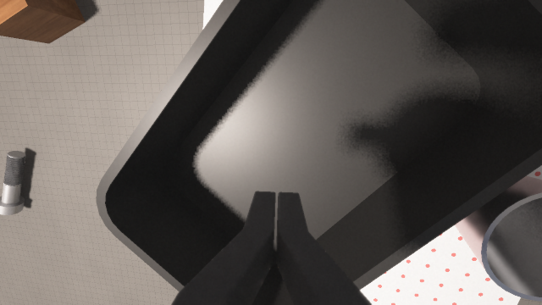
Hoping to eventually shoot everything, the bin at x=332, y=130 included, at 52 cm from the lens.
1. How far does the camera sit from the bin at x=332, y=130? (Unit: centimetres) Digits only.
22.7
